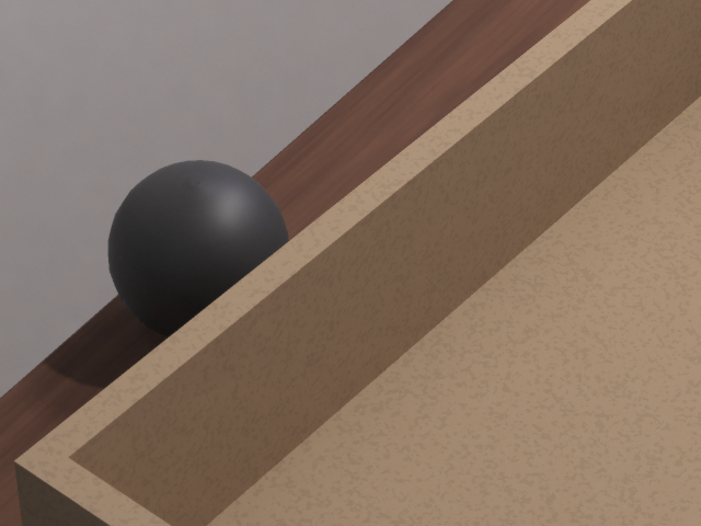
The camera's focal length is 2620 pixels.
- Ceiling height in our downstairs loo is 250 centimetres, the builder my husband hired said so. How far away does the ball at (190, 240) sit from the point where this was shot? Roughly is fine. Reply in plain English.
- Its depth is about 79 centimetres.
